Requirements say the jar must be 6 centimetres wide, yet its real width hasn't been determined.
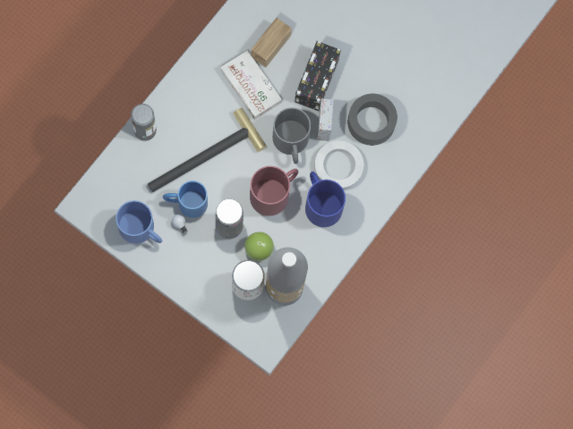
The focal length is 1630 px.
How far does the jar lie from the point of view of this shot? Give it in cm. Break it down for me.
True size ≈ 6.3 cm
Edges: (215, 218), (243, 218)
Apparent size = 243 − 215 = 28 px
Distance = focal length × true size / apparent size = 1630 × 6.3 / 28 = 366.8 cm
